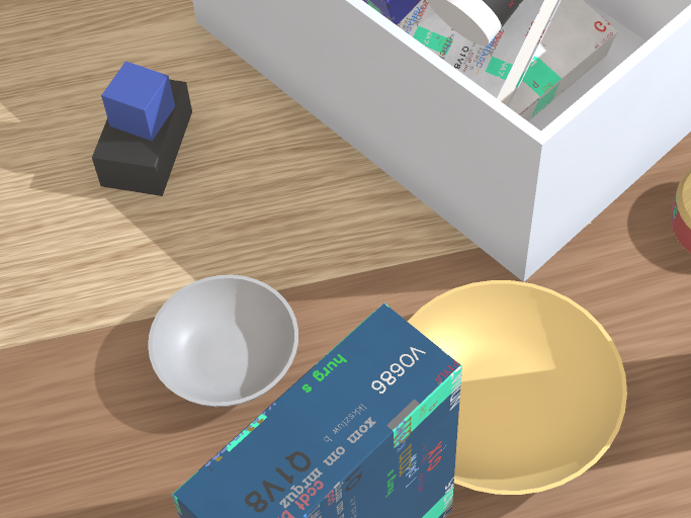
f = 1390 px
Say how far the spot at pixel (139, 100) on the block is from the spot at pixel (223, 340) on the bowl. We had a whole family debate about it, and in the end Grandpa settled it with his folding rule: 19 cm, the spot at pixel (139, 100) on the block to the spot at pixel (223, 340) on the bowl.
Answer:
19 cm
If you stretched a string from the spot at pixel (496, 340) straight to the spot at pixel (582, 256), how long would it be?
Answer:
10.2 cm
